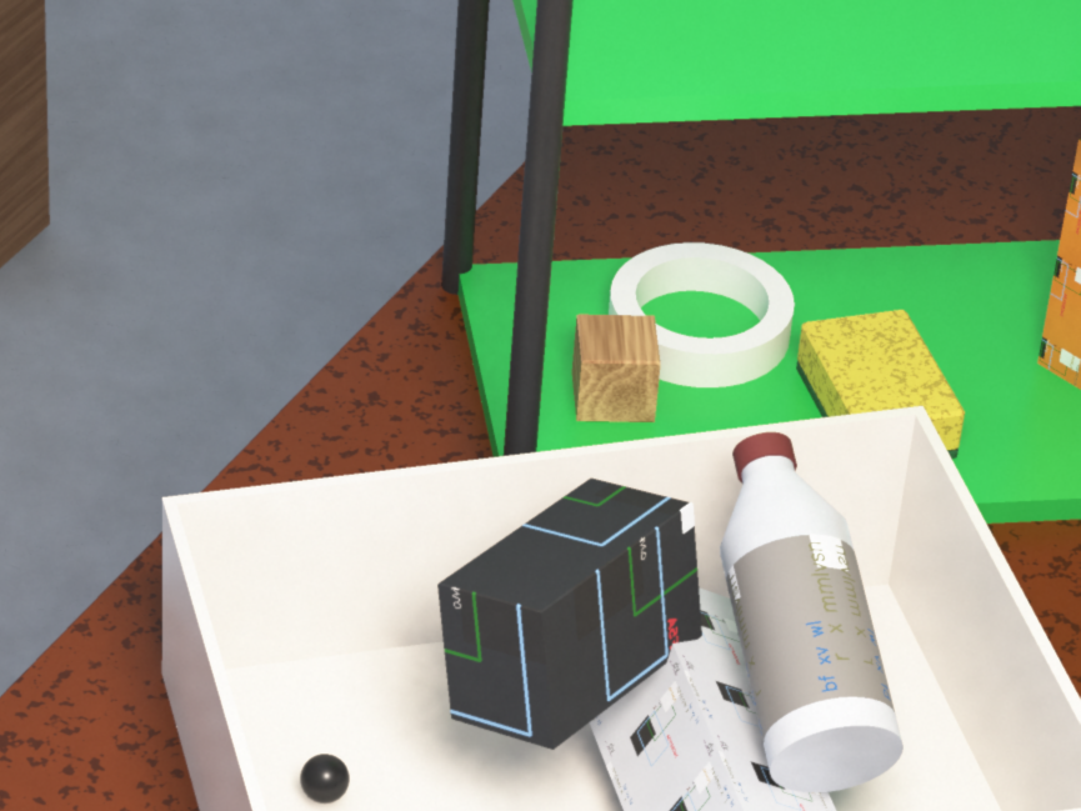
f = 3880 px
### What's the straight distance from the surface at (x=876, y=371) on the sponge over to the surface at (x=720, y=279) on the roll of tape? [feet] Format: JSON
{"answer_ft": 0.4}

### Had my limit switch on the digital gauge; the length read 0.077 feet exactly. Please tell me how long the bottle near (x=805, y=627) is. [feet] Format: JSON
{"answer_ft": 0.6}

